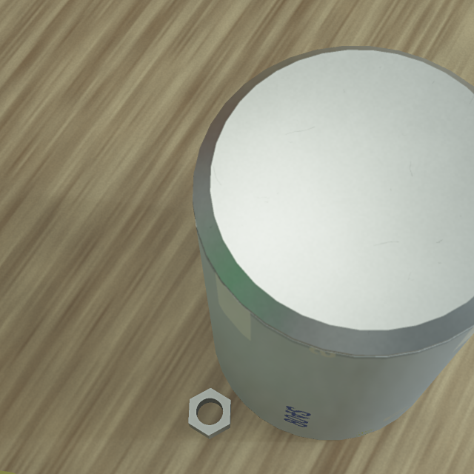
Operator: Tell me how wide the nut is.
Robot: roughly 1.3 cm
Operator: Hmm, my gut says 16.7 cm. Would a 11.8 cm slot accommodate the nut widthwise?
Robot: yes
